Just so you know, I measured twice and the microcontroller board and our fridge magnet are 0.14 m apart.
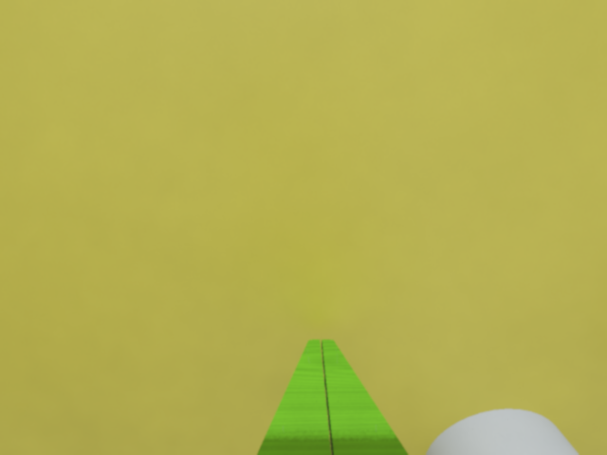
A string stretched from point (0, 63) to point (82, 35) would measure 0.029 m.
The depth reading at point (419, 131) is 0.109 m.
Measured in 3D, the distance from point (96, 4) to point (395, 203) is 0.117 m.
